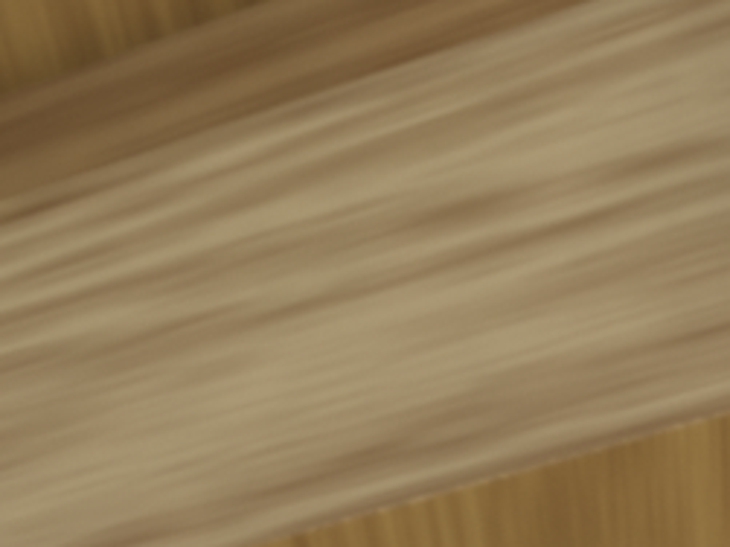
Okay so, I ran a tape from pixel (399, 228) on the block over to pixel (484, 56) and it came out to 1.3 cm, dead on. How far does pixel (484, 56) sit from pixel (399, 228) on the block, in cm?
1.3 centimeters
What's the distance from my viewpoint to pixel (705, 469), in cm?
12.9 centimeters
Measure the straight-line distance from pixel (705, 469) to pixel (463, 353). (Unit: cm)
4.4 centimeters
